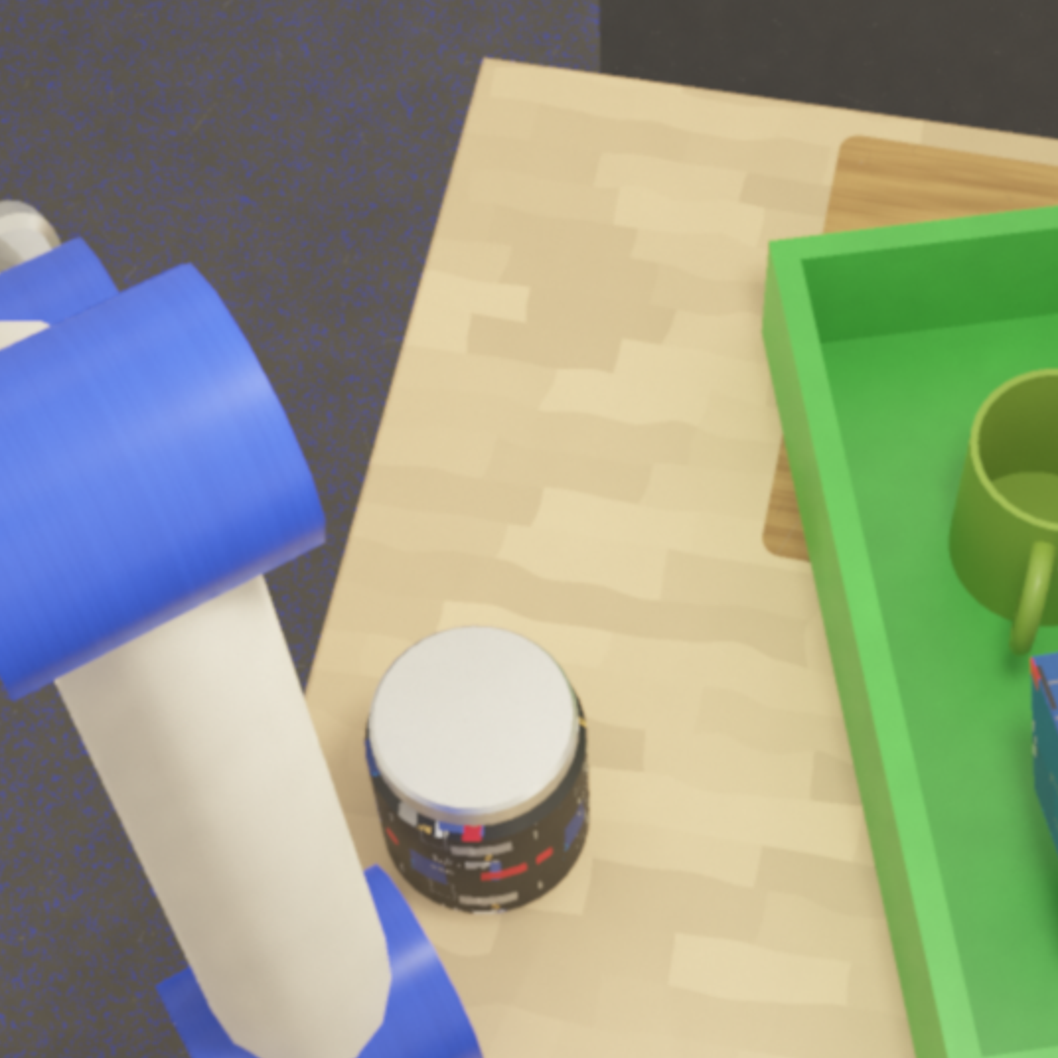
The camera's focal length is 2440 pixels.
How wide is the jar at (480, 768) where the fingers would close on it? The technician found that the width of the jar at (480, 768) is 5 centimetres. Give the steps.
Real span ~ 5.0 cm (your figure)
No estimate is needed, so the answer is 5.0 cm.
